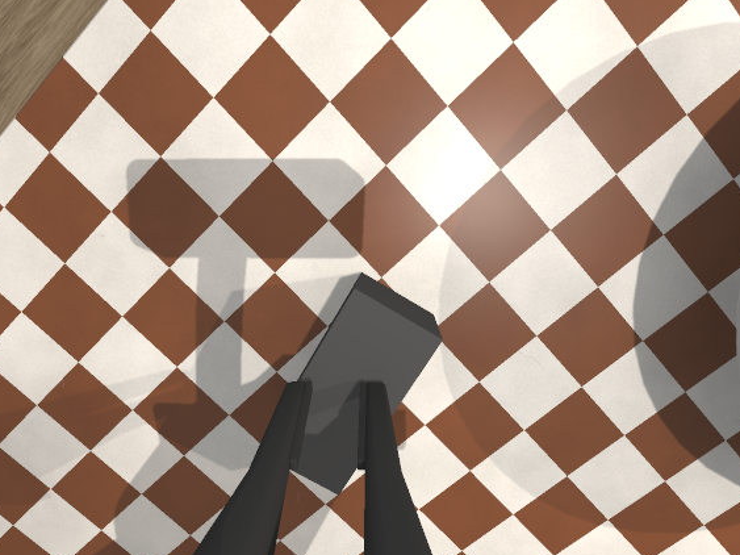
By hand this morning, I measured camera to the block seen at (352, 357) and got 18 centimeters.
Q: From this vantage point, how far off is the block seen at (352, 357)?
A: 18 centimeters
